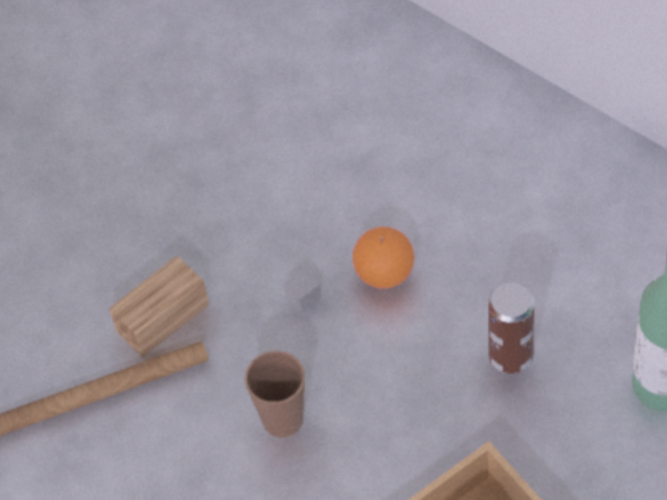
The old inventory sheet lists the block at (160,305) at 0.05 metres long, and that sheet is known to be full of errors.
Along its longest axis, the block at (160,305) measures 0.11 metres.
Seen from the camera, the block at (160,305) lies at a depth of 2.65 metres.
